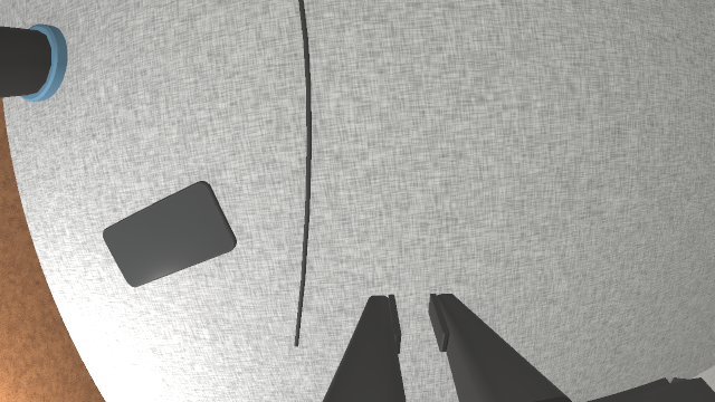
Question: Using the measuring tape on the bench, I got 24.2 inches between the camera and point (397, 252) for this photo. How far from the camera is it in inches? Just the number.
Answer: 24.2

